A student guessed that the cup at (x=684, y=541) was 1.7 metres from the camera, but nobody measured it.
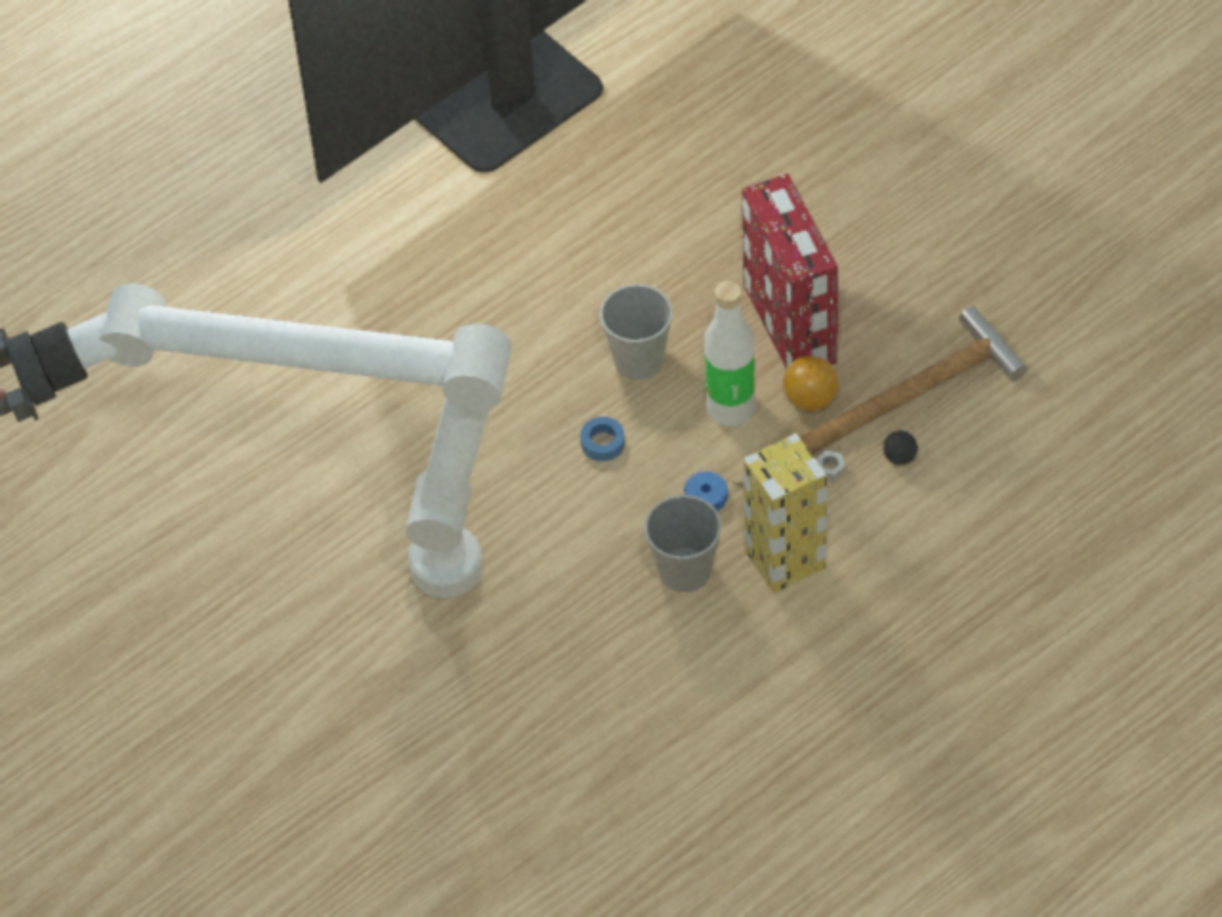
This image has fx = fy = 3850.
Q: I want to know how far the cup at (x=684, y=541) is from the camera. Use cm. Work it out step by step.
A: True size ≈ 11.3 cm
Opposite edges: (683, 495), (683, 591)
Size in pixels = 591 − 495 = 96 px
Depth = focal length × true size ÷ size in pixels = 3850 × 11.3 ÷ 96 = 453.2 cm
